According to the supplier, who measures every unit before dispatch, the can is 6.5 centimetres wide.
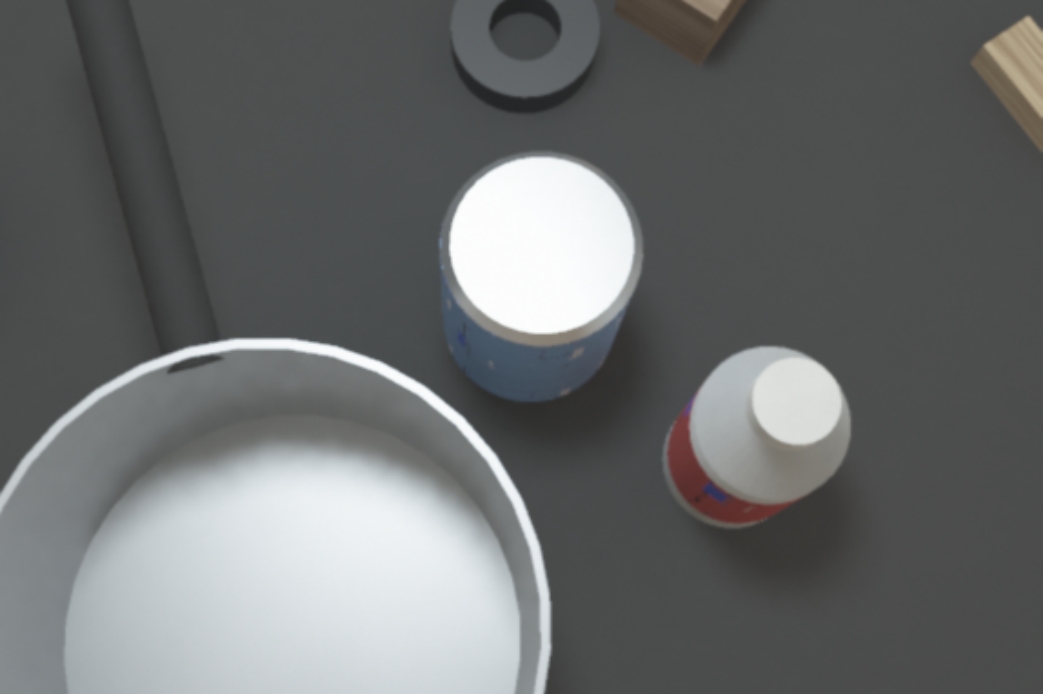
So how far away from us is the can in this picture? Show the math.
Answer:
Actual size ~ 6.5 cm (from the question)
Endpoints: (442, 276), (638, 276)
Size in the image = 638 - 442 = 196 px
Focal length ~ 1480 px
Distance from the camera = focal length * actual size / size in the image = 1480 * 6.5 / 196 = 49.1 cm
